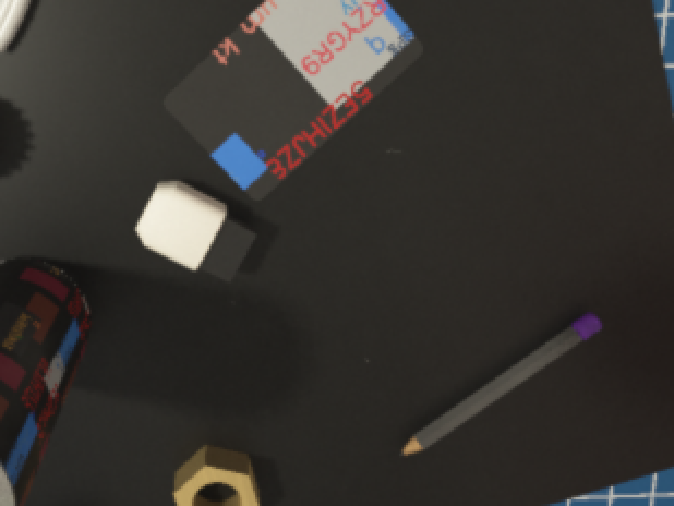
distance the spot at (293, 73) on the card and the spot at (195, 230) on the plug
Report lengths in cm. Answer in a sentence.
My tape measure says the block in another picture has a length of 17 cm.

My estimate is 6.9 cm.

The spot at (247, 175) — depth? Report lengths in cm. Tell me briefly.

Maybe 30.9 cm.

